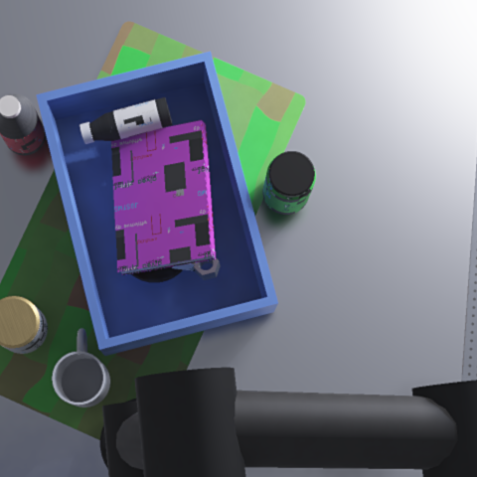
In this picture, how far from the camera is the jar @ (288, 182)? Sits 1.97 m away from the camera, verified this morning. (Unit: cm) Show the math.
Depth = 197.0 cm (your figure)
So the depth is 197.0 cm.
